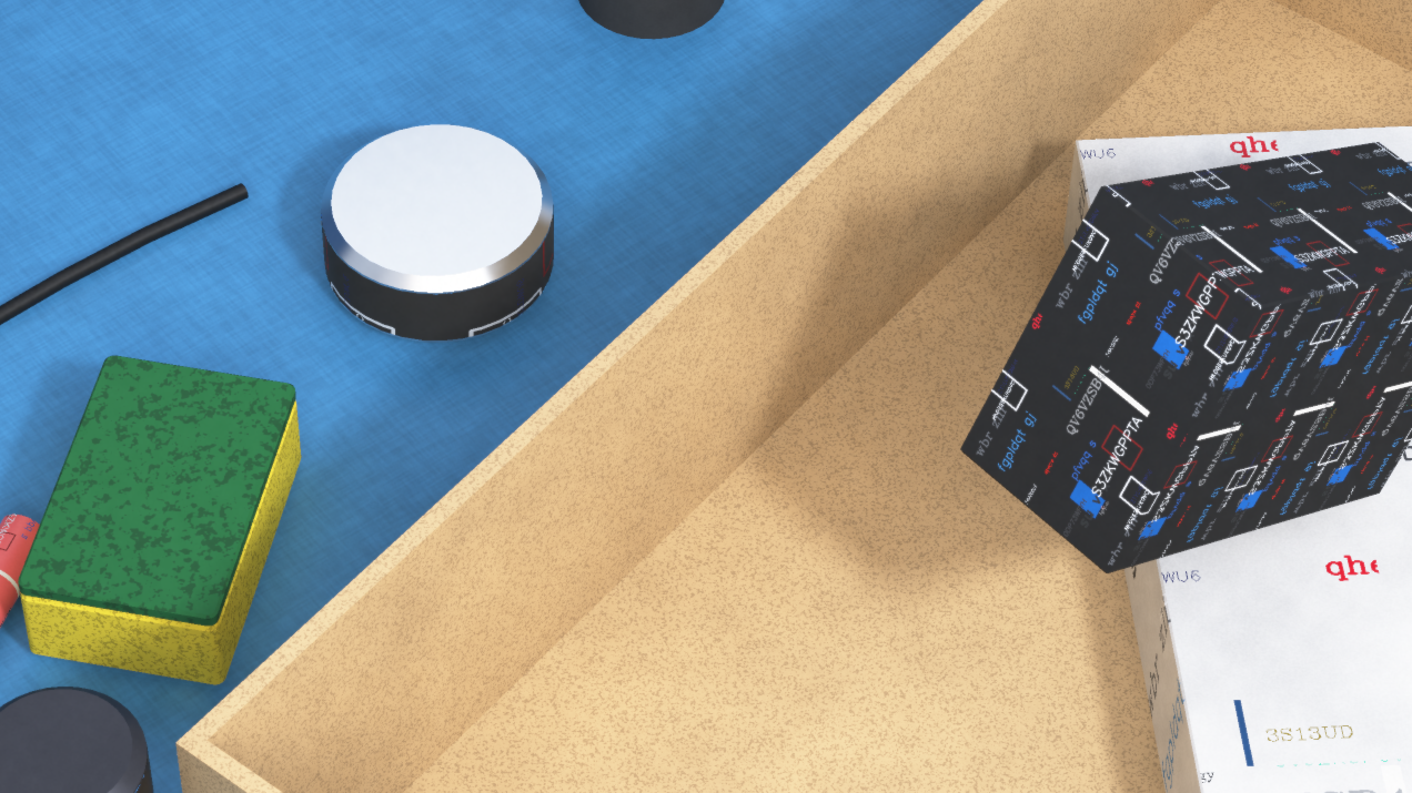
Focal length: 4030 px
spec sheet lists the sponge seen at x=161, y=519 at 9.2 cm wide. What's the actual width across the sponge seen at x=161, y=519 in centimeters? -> 9.2 cm.
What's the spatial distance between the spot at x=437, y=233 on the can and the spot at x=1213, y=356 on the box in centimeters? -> 44.3 cm.
